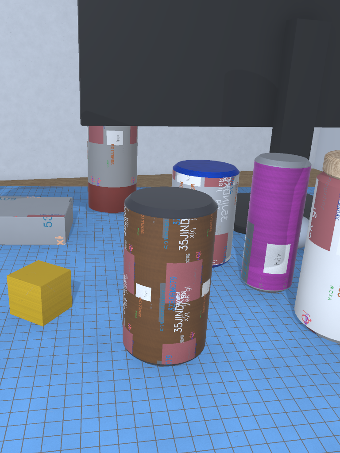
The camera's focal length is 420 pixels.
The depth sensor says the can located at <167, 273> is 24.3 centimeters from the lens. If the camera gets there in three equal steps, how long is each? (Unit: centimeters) 8.1 centimeters
